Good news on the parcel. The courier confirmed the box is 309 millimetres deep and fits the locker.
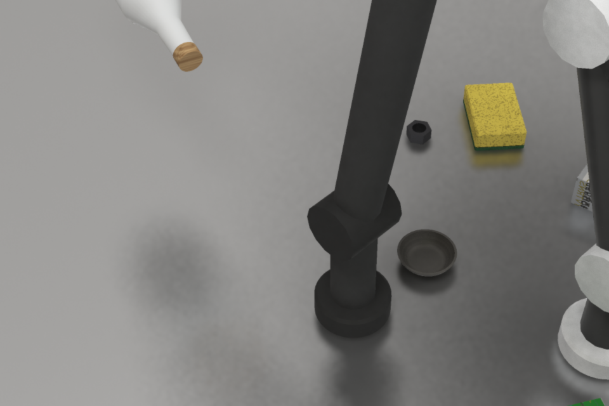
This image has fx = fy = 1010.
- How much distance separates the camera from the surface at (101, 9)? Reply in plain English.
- Along the camera's viewing axis, the surface at (101, 9) is 1735 millimetres out.
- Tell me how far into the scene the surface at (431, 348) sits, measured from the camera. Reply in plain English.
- The distance between the lens and the surface at (431, 348) is 1245 millimetres.
